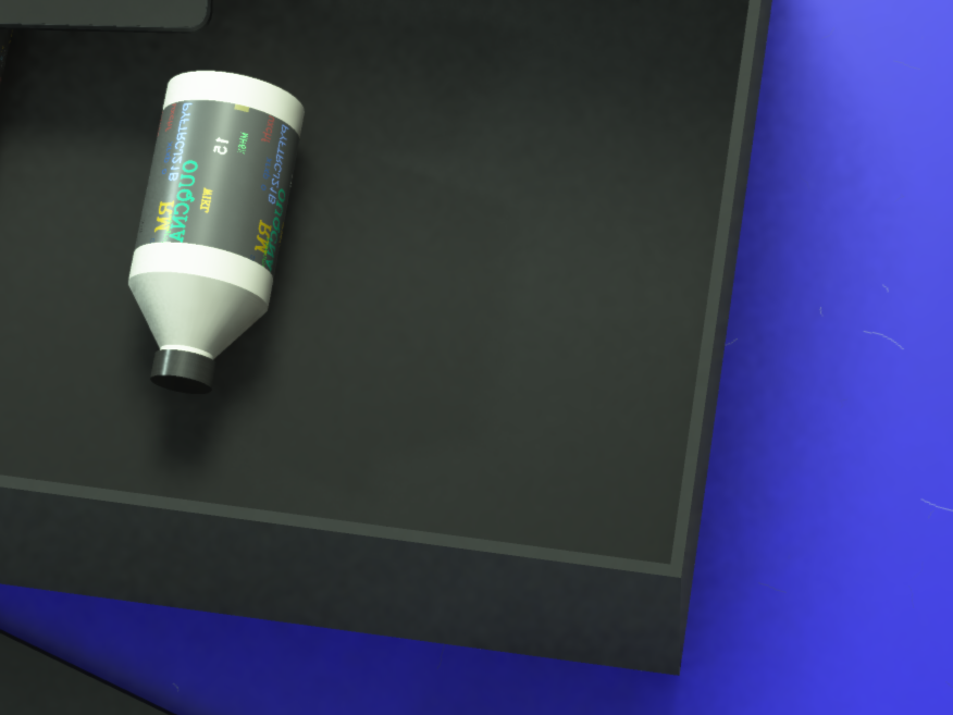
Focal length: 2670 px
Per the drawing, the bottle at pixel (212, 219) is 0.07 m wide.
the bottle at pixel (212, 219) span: 0.16 m
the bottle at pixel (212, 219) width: 0.07 m
